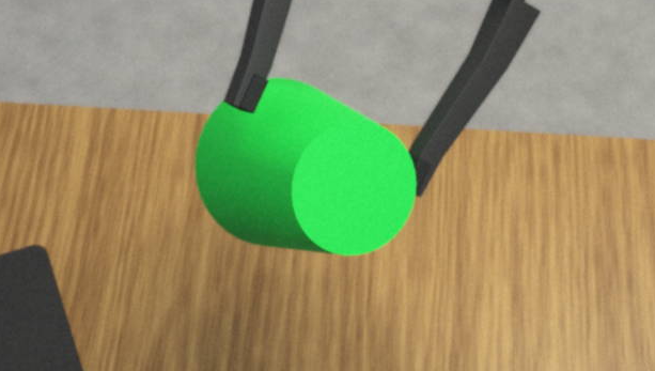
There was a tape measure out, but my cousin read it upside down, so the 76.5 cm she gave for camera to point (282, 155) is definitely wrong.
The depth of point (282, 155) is 63.1 cm.
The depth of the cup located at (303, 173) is 62 cm.
